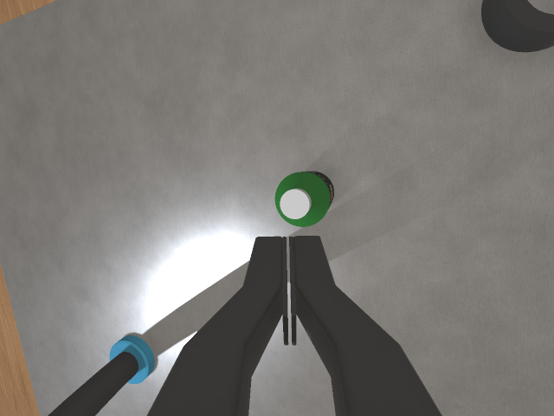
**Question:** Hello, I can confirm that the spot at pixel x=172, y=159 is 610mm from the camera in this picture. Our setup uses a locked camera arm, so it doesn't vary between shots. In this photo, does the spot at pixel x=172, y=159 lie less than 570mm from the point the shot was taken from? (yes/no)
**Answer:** no

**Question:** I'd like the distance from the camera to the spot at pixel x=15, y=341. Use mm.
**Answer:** 2599

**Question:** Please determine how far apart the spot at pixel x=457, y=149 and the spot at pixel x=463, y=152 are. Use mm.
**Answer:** 11

